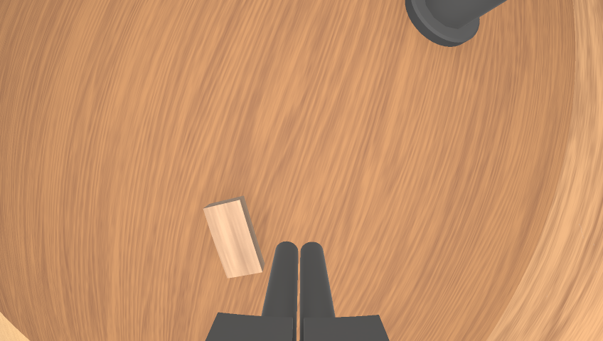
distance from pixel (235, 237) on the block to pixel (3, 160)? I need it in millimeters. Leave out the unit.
445

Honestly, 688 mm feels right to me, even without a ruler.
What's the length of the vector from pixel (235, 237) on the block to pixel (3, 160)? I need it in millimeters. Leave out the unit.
445

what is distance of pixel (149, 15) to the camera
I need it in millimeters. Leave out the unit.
243

